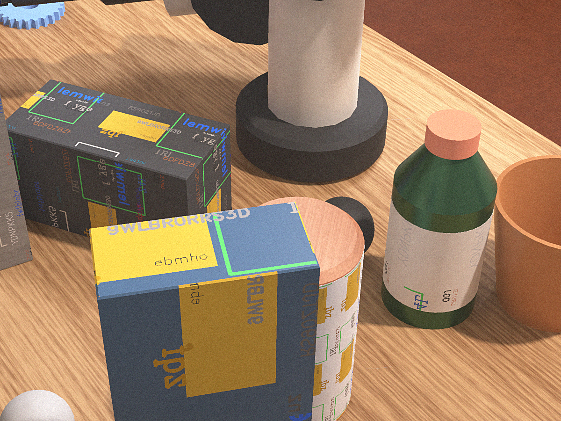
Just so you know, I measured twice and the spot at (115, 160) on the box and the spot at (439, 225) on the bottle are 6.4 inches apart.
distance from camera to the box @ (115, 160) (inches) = 19.2
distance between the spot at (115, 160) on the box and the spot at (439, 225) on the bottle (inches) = 6.4
